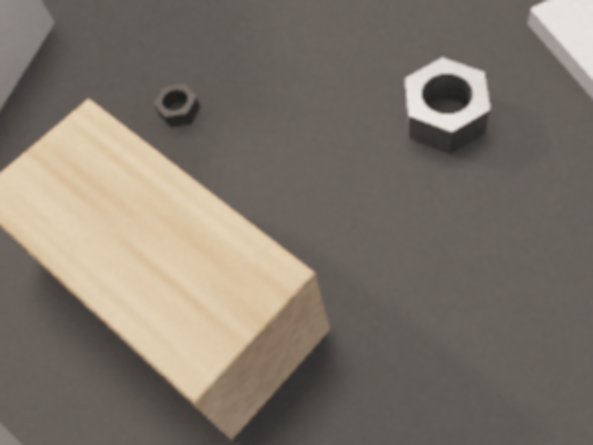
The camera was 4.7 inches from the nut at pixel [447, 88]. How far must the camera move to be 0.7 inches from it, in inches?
4 inches
